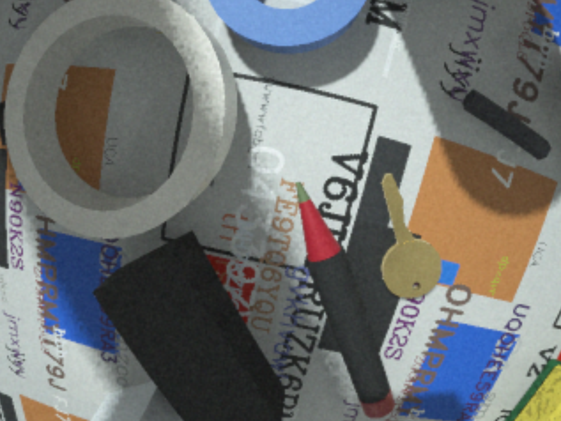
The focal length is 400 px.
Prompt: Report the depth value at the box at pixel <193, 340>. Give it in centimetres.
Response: I'd estimate 15.4 centimeters.

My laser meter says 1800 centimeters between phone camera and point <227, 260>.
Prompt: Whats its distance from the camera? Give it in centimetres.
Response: That 1800 centimeters doesn't fit this picture. I'd estimate 17.5 centimeters.

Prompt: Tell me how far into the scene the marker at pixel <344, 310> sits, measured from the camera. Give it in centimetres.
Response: Close to 15.8 centimeters.

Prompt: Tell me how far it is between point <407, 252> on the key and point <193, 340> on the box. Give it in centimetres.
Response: Roughly 9.7 centimeters.

